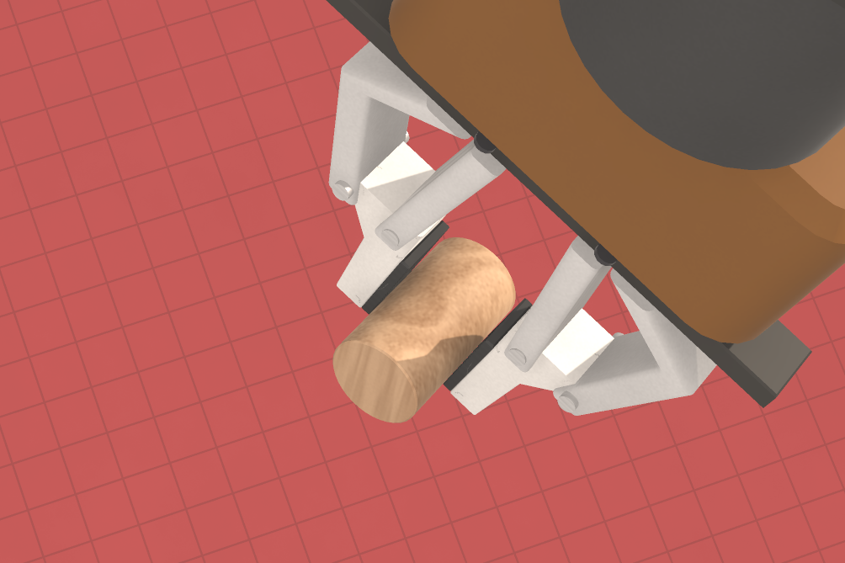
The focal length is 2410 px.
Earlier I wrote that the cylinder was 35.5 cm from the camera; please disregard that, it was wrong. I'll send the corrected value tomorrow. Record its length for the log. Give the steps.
Distance ≈ 56.3 cm
Opposite edges: (354, 402), (497, 256)
Size in the image = √((497 − 354)² + (402 − 256)²) = 204 px
True size = distance × size in the image / focal length = 56.3 × 204 / 2410 = 4.8 cm
